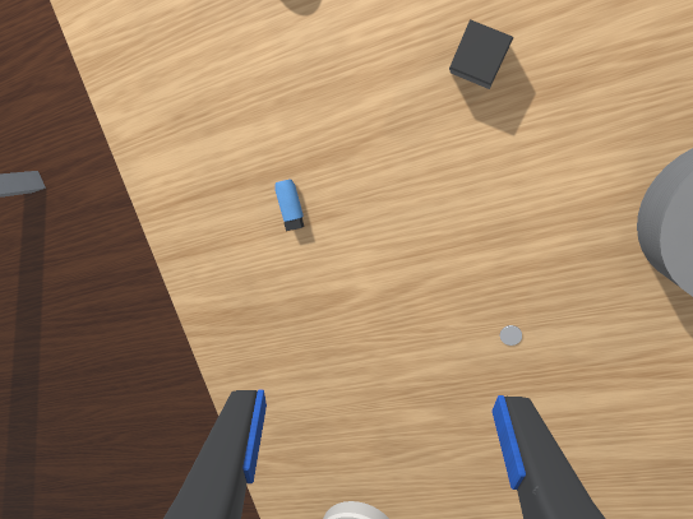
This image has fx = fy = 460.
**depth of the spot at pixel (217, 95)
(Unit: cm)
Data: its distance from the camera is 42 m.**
Roughly 42 cm. The 42 m figure must have the wrong number or unit.

